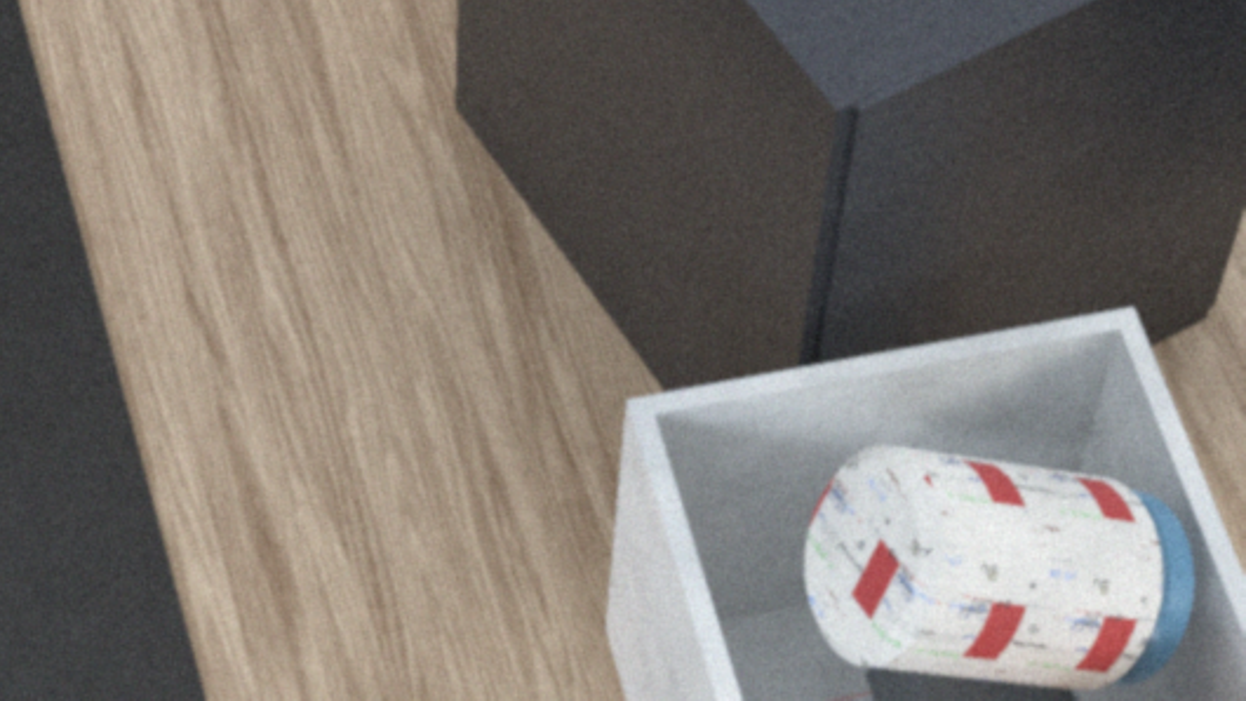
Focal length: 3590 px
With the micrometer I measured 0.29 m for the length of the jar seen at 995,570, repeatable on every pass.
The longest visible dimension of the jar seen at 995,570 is 0.29 m.
